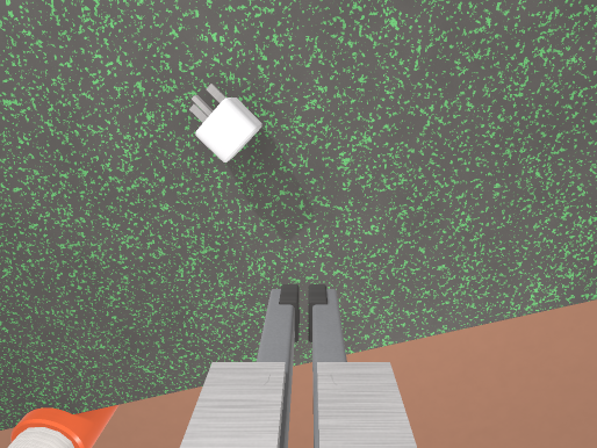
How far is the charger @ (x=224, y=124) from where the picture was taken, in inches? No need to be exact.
Roughly 12 inches
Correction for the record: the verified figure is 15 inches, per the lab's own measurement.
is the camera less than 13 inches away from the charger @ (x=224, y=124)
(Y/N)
N
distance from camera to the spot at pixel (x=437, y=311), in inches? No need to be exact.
Roughly 19 inches
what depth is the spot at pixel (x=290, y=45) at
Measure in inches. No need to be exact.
Roughly 16 inches
